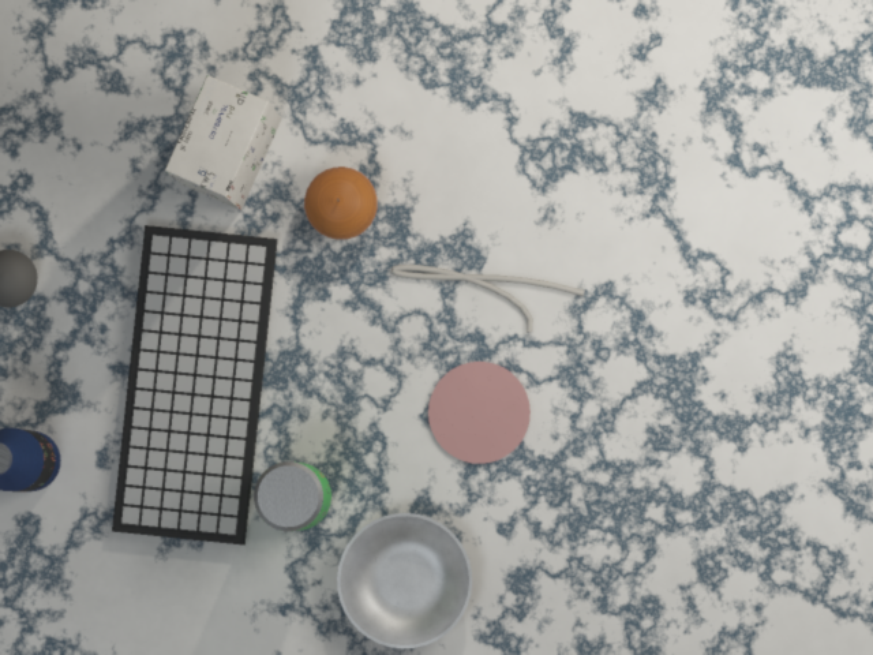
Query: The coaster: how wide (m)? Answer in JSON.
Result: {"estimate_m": 0.1}
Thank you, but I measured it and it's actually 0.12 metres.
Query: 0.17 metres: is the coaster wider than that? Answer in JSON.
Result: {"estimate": false}
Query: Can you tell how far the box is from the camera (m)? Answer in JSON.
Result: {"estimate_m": 4.23}
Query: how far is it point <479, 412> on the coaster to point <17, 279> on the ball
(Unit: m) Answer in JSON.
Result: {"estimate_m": 0.57}
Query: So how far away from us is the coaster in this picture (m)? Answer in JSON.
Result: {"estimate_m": 4.41}
